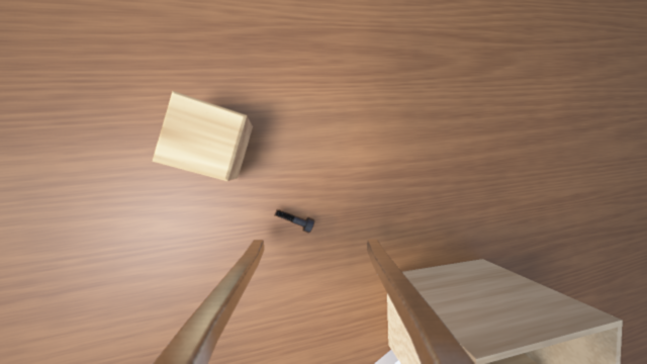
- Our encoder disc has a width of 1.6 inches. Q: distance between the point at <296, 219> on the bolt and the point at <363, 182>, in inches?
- 2.5 inches
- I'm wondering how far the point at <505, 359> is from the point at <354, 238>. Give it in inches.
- 5.9 inches
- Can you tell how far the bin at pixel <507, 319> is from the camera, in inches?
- 5.3 inches
